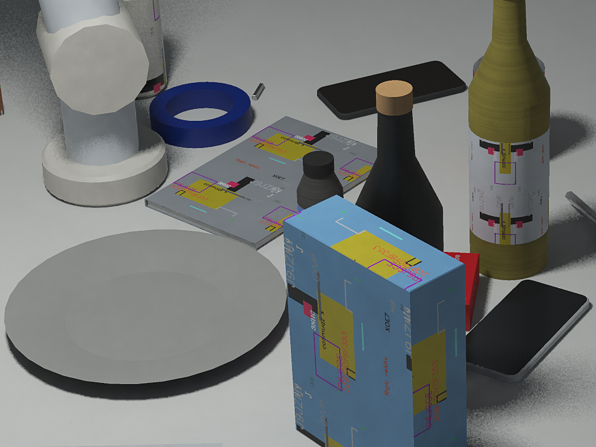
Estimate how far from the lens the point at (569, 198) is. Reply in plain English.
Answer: Approximately 2.06 meters.
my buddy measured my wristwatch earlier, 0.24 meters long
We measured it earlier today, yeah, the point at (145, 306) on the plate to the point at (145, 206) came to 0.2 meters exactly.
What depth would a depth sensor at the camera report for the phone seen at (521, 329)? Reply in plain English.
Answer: That's 1.89 meters.
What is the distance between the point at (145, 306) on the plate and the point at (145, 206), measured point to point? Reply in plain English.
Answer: Straight line: 0.2 meters.
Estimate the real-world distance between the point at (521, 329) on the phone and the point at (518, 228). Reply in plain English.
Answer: It comes to 0.11 meters.
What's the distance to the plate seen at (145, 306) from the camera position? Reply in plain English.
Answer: It's 1.97 meters away.
